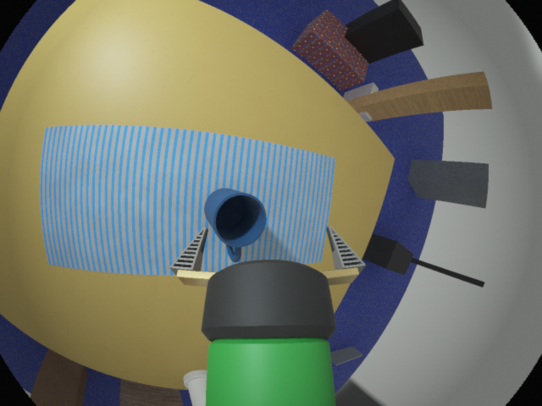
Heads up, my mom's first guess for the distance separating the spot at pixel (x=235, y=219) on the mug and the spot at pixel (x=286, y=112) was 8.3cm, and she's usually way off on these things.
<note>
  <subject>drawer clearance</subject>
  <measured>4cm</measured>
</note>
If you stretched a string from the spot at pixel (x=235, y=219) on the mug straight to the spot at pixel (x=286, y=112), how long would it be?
22.2cm

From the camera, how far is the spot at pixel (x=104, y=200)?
22.1cm

